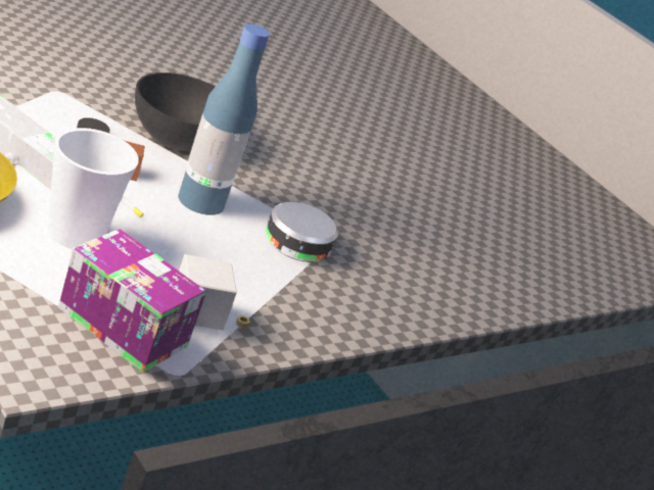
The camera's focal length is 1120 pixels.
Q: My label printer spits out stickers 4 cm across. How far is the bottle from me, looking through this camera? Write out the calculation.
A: True size ~ 5.9 cm
Opposite edges: (203, 111), (252, 127)
Size in the image = sqrt((252 - 203)**2 + (127 - 111)**2) = 52 px
Distance from the camera = focal length * true size / size in the image = 1120 * 5.9 / 52 = 127.1 cm
